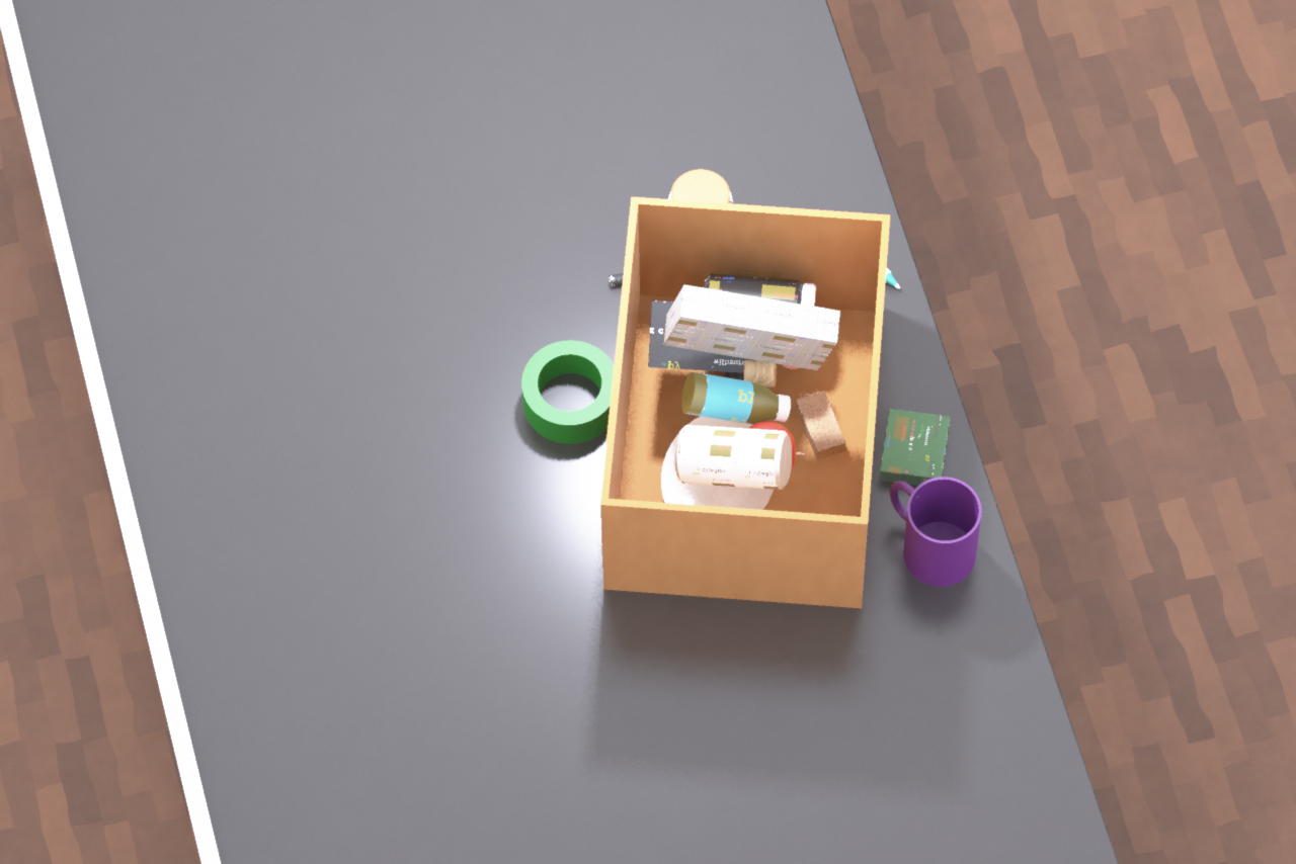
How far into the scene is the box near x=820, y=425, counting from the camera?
I'd say 18 ft.
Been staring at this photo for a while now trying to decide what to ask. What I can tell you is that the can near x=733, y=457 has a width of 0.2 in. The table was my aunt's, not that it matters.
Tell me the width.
0.2 in can't be right. It looks like about 0.2 ft.
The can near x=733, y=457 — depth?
I'd say 17.2 ft.
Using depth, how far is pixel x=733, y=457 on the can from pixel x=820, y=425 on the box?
They're about 0.9 ft apart.
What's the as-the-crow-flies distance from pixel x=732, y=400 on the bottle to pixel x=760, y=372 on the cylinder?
Approximately 0.2 ft.
